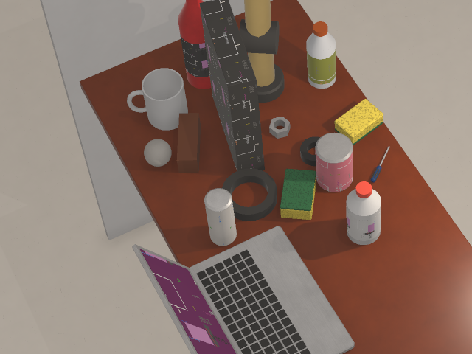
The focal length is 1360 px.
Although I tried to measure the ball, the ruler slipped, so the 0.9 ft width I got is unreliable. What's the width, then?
0.2 ft or so.
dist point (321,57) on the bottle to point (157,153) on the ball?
Somewhere around 1.3 ft.
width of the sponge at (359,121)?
roughly 0.2 ft
